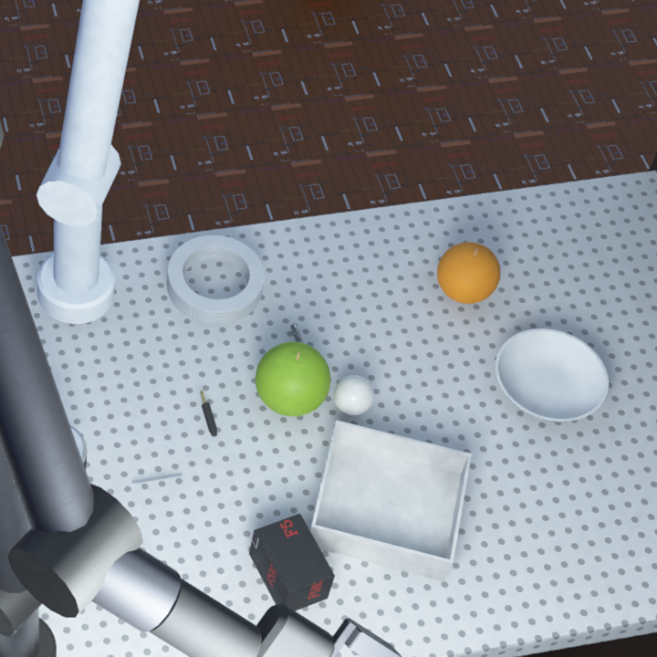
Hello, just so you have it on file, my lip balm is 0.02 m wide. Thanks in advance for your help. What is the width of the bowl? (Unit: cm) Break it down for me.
Depth ≈ 177.4 cm
Edge pixels: (500, 349), (603, 401)
Size in the image = √((603 - 500)² + (401 - 349)²) = 115 px
Focal length ≈ 1630 px
Actual size = depth × size in the image / focal length = 177.4 × 115 / 1630 = 12.5 cm
